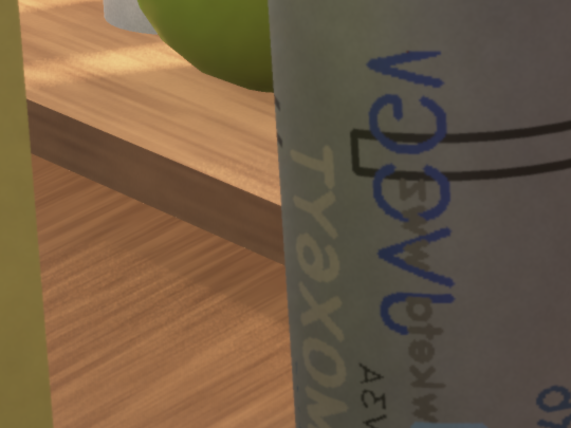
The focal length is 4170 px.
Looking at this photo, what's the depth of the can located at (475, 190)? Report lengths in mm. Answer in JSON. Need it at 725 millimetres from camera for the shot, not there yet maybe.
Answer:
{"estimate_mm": 677}
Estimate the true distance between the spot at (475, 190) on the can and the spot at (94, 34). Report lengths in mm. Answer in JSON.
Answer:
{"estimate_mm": 363}
